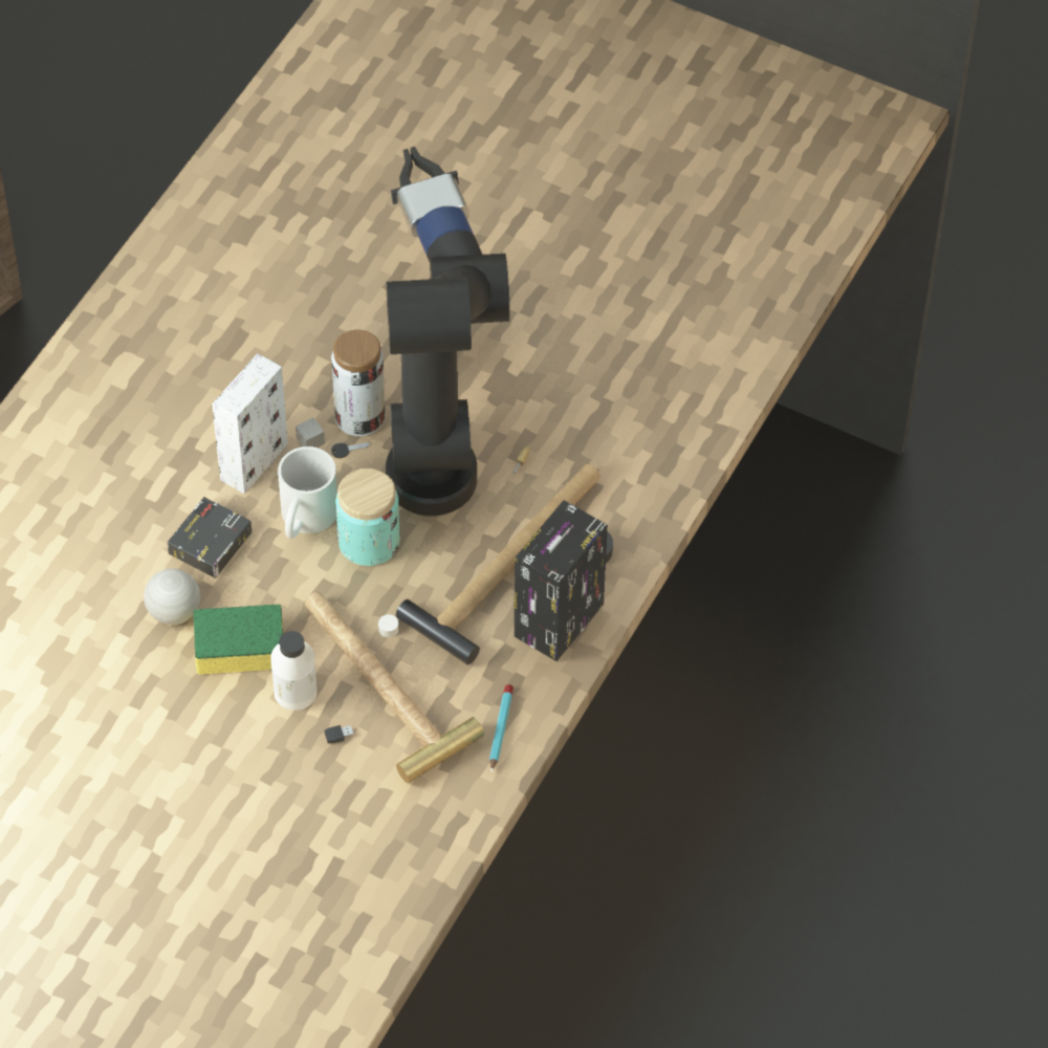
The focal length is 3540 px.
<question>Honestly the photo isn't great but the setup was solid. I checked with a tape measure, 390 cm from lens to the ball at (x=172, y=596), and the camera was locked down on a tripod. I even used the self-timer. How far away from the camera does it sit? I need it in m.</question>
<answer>3.9 metres</answer>
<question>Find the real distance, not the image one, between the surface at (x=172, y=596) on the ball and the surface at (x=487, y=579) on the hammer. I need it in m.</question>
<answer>approx. 0.35 metres</answer>
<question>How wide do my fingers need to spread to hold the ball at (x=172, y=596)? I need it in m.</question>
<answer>approx. 0.06 metres</answer>
